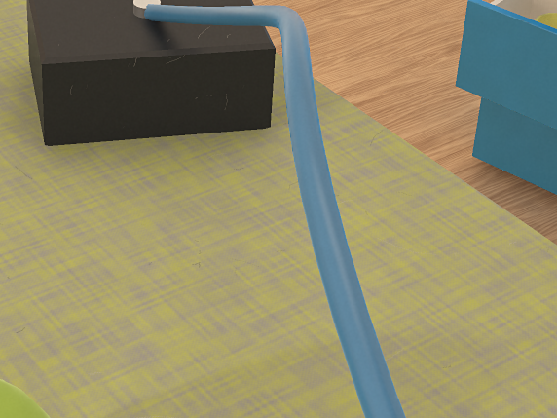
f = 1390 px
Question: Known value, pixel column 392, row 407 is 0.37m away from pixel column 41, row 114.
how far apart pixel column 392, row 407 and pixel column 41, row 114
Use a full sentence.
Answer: Measured in 3D, the distance from pixel column 392, row 407 to pixel column 41, row 114 is 0.37m.

